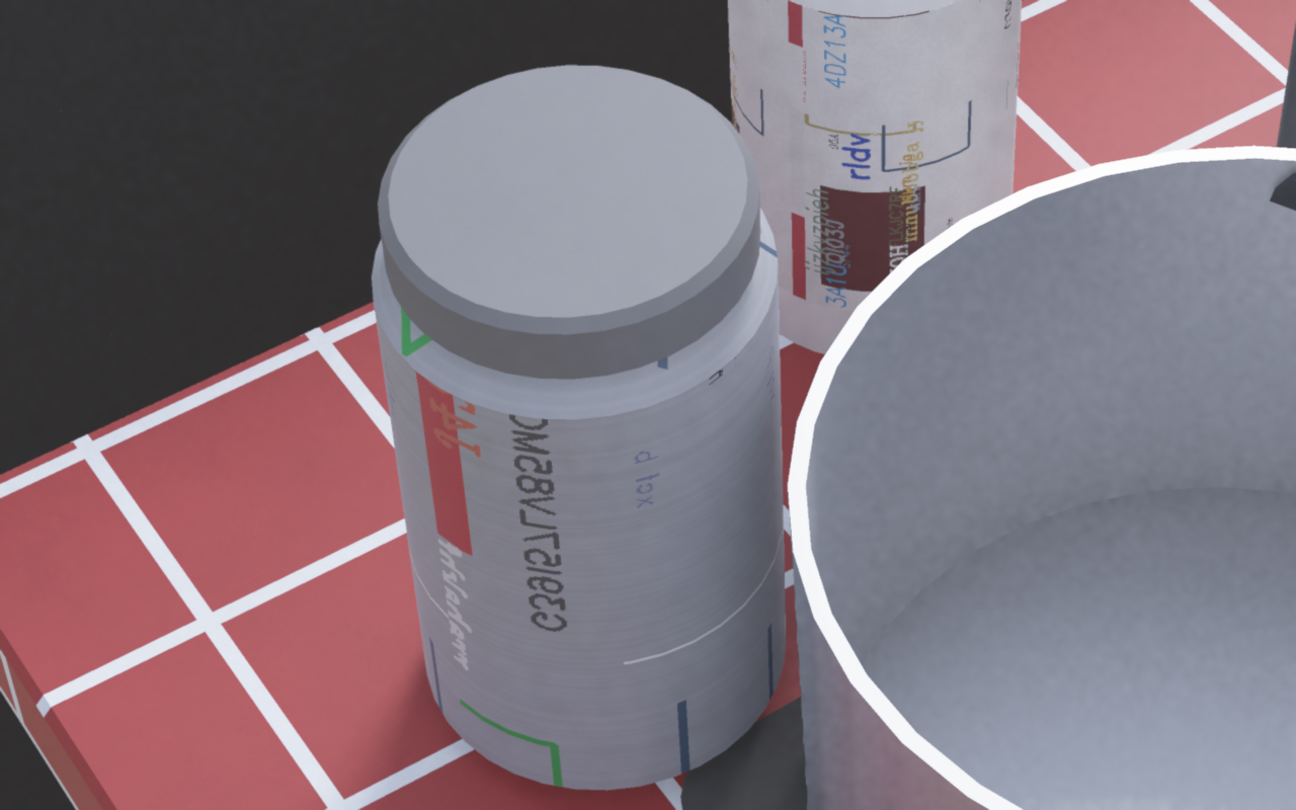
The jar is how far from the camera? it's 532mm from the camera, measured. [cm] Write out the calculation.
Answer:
Distance from the camera: about 53.2 cm (given)
There's nothing to calculate: the depth is 53.2 cm.
